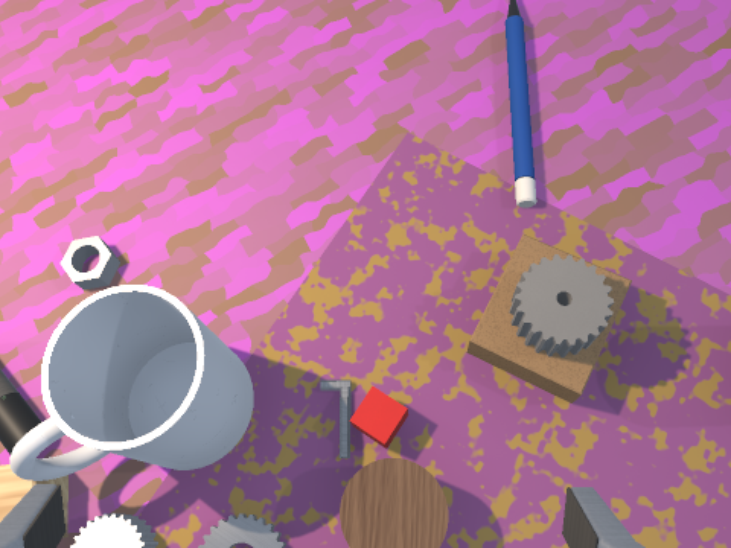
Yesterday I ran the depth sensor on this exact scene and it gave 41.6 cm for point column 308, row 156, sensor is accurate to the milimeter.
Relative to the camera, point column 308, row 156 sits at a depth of 41.6 cm.
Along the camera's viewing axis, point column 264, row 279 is 39.1 cm out.
